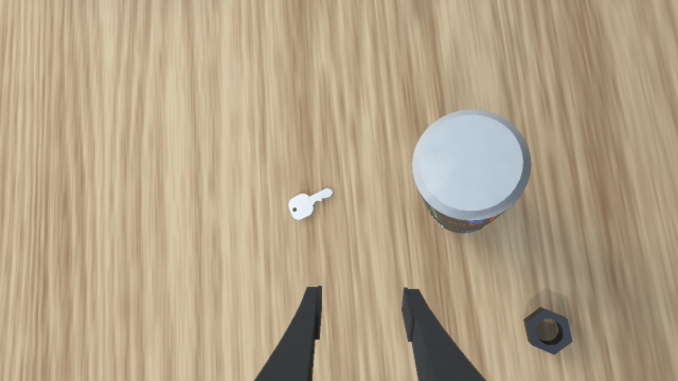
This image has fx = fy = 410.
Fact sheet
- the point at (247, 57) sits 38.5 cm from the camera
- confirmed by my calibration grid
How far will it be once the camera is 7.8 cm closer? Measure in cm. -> 30.7 cm
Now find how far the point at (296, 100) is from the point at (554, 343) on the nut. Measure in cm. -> 27.4 cm
